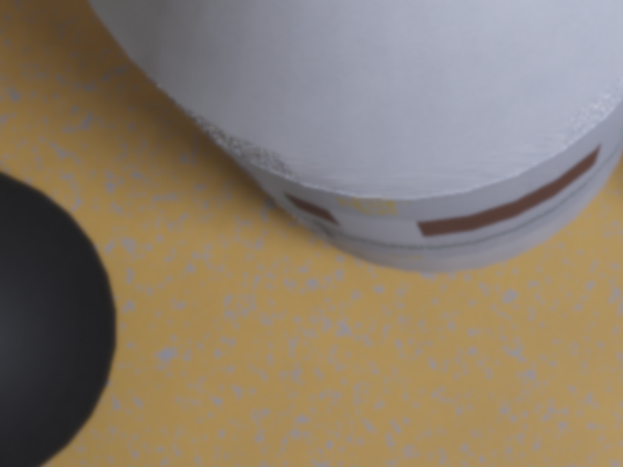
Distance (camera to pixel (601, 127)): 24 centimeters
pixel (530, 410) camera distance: 34.1 centimeters
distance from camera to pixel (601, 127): 24 centimeters
